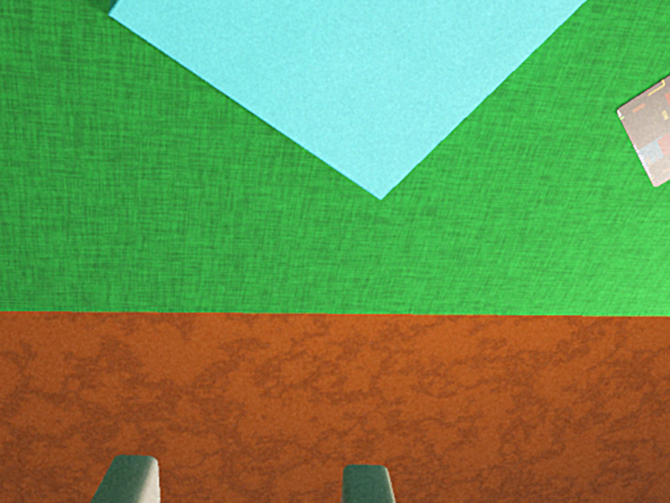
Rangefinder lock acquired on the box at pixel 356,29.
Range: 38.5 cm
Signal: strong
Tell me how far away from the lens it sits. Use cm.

38.5

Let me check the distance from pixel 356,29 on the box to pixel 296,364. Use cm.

156.4

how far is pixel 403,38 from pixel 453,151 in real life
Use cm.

11.9

